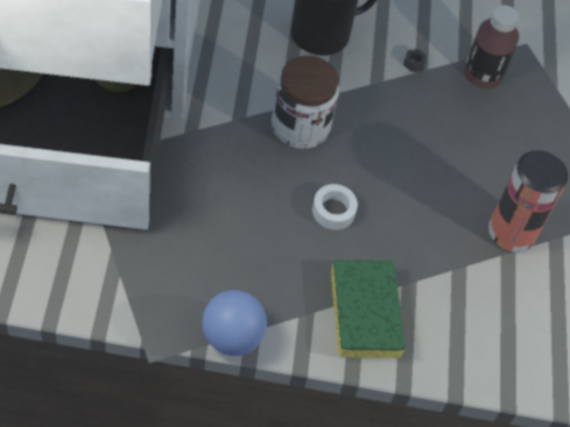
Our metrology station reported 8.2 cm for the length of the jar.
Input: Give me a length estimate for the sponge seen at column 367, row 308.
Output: Approximately 7.6 cm
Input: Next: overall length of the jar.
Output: 8.2 cm
